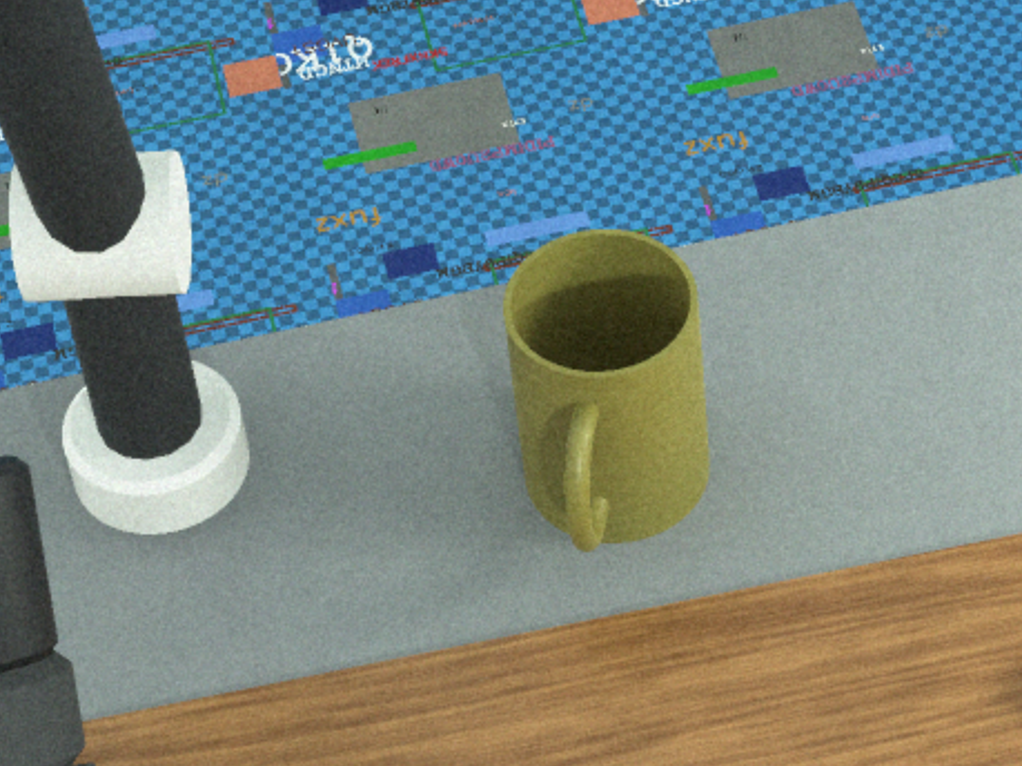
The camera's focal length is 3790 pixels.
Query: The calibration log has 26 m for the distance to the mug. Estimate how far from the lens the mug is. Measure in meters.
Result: 26 m can't be right. It looks like about 1.5 m.
